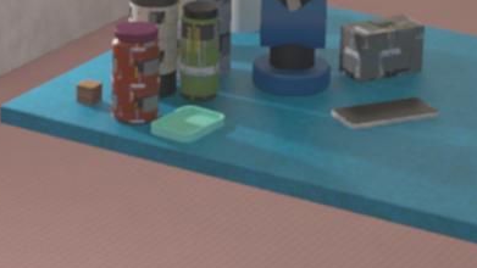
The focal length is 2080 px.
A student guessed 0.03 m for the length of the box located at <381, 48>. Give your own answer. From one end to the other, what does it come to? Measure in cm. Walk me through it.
Depth ≈ 337.7 cm
Edge pixels: (339, 56), (422, 41)
Span in the image = √((422 - 339)² + (56 - 41)²) = 84 px
Actual span = depth · span in the image / focal length = 337.7 · 84 / 2080 = 13.6 cm
